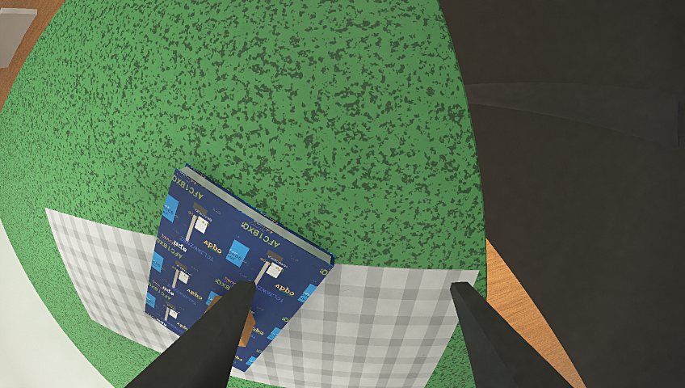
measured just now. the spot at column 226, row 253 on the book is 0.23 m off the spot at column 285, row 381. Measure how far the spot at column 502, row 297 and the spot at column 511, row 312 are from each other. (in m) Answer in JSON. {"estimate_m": 0.219}
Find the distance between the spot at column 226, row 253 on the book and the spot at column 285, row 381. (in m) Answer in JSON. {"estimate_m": 0.23}
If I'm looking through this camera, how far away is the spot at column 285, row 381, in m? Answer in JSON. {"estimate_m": 0.311}
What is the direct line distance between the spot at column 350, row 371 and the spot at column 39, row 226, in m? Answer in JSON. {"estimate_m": 0.575}
